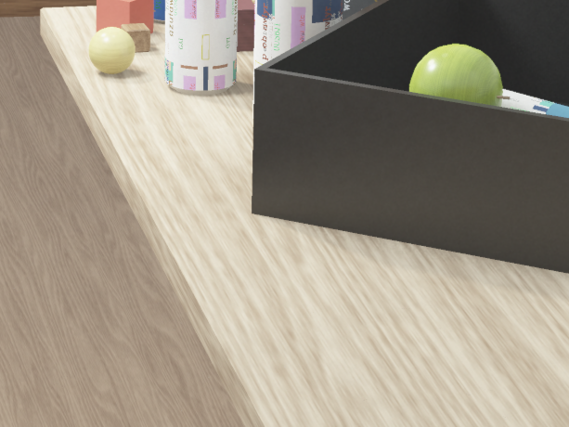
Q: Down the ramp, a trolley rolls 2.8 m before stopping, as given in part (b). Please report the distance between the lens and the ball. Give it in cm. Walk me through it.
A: Physical size ~ 4.1 cm
Opposite edges: (95, 34), (127, 66)
Size in the image = sqrt((127 - 95)**2 + (66 - 34)**2) = 45 px
Focal length ~ 2940 px
Depth = focal length * physical size / size in the image = 2940 * 4.1 / 45 = 267.9 cm
